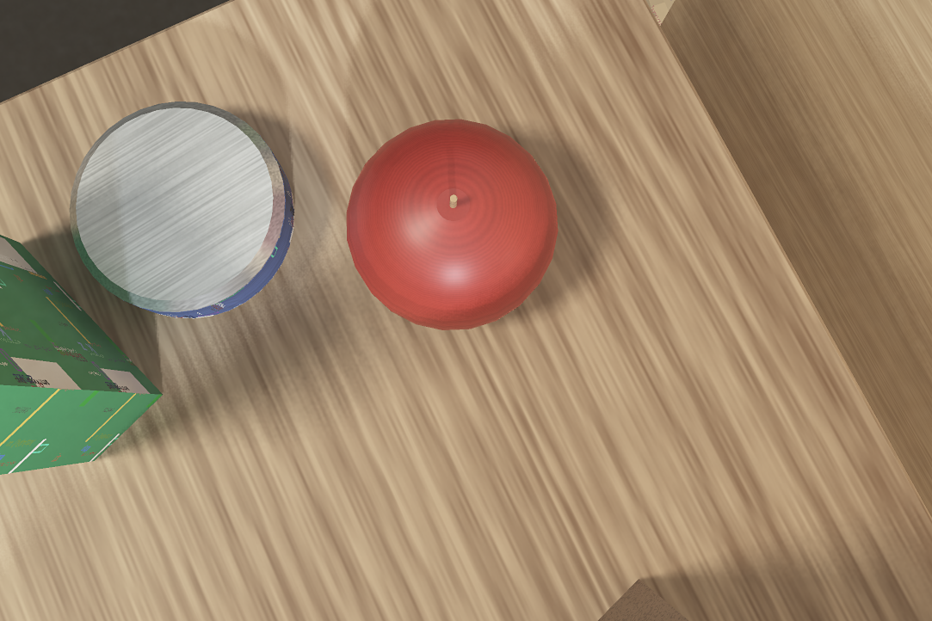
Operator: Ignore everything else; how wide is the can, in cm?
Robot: around 8.4 cm
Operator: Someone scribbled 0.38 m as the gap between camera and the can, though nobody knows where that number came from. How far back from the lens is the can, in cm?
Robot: around 38.3 cm
